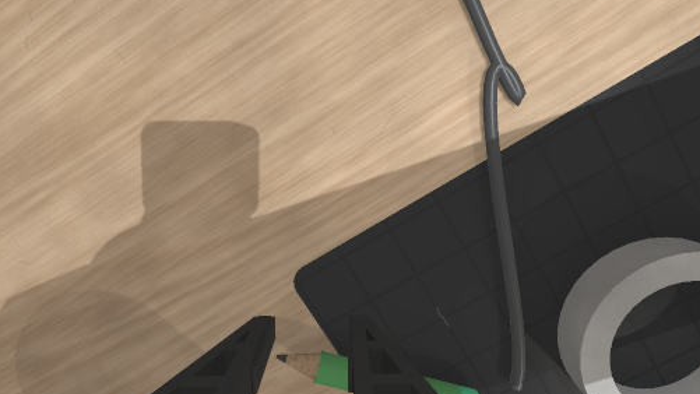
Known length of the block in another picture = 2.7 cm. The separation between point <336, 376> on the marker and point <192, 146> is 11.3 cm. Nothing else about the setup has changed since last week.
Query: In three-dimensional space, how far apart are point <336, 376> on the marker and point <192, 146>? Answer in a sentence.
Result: It comes to 11.3 cm.
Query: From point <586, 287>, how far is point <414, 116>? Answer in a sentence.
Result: It comes to 10 cm.
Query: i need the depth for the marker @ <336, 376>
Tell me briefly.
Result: Depth: 17 cm.
